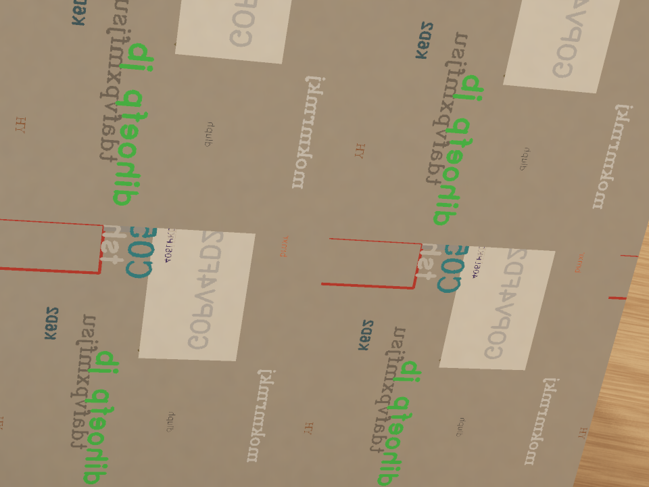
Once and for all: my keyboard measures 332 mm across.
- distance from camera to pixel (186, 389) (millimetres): 295
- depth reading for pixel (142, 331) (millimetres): 286
